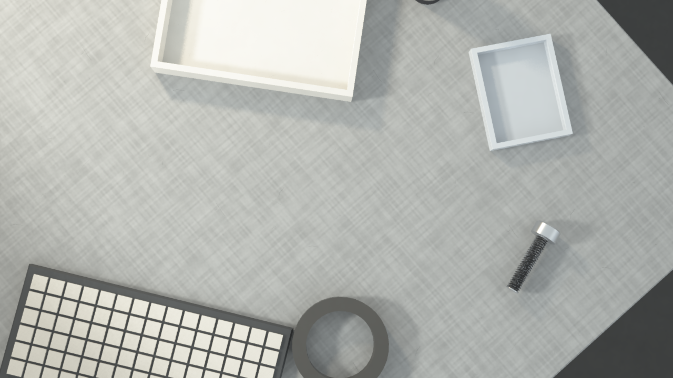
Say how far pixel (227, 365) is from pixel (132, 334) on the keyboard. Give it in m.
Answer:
My estimate is 0.11 meters.
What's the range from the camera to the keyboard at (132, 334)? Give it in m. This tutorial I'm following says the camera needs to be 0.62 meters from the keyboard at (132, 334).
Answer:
About 1.01 meters from the camera.
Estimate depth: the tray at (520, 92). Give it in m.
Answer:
Estimated at 1.062 meters.
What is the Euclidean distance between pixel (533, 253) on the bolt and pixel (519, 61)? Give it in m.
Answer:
I'd say 0.222 meters.
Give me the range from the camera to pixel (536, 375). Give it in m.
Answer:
It's about 1.037 meters away.
